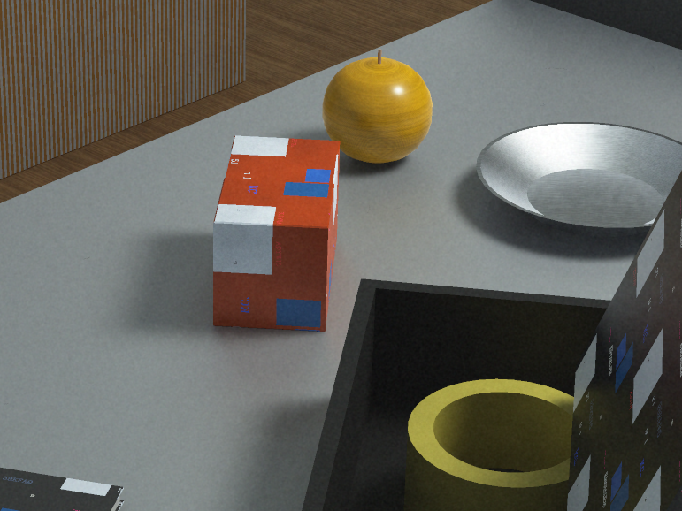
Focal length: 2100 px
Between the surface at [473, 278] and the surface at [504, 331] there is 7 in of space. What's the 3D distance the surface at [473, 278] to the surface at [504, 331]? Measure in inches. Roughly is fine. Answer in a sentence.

The surface at [473, 278] and the surface at [504, 331] are 7 in apart.

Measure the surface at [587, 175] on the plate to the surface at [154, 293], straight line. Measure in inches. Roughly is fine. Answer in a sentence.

Measured in 3D, the distance from the surface at [587, 175] on the plate to the surface at [154, 293] is 14 in.

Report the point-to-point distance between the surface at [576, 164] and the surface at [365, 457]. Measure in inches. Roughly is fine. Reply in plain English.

Straight-line distance, the surface at [576, 164] to the surface at [365, 457]: 17 in.

